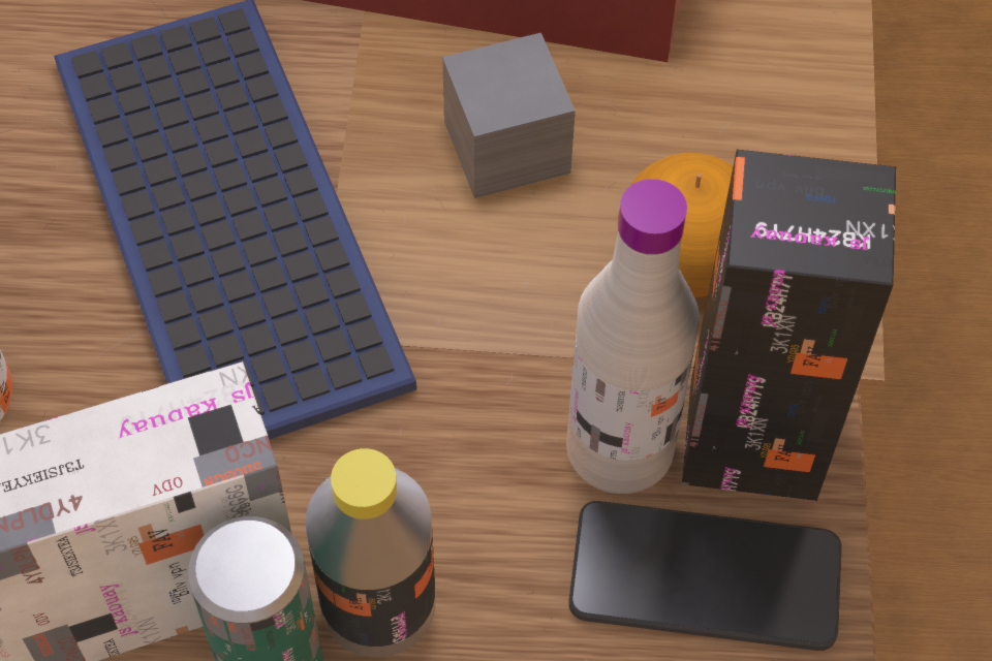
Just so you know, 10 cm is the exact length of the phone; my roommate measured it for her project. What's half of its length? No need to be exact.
Going by the figure you gave, it's 5 cm.
